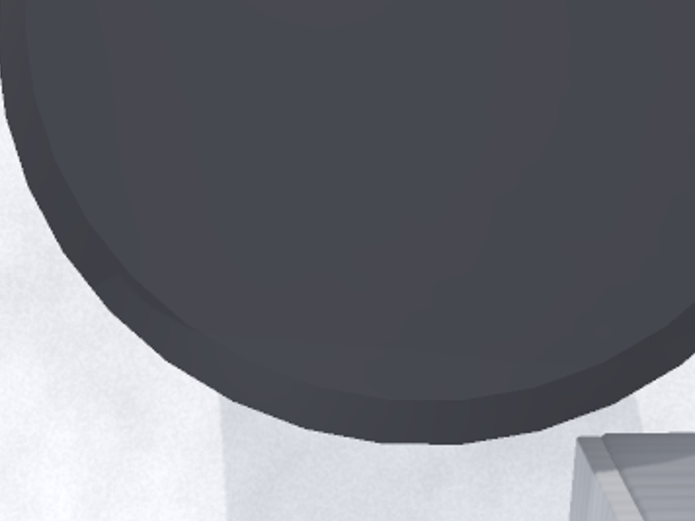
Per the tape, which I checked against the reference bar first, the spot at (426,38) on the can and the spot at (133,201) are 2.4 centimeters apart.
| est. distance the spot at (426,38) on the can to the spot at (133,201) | 2.4 centimeters. |
